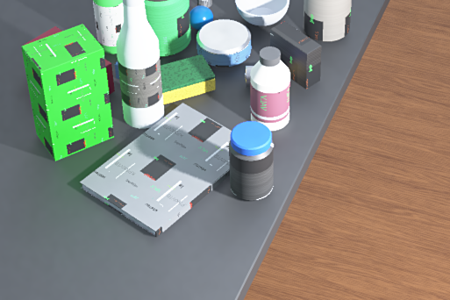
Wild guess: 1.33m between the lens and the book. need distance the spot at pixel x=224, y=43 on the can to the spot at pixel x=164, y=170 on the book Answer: 0.27m
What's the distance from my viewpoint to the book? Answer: 1.72m
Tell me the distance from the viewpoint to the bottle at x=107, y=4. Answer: 1.87m
